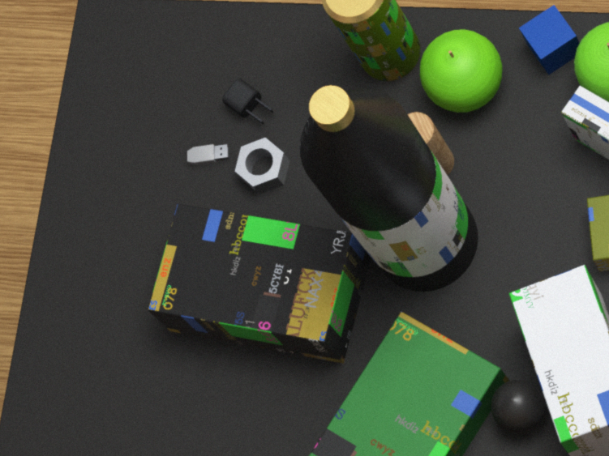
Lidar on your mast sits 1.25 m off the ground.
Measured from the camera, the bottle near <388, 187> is 2.04 m away.
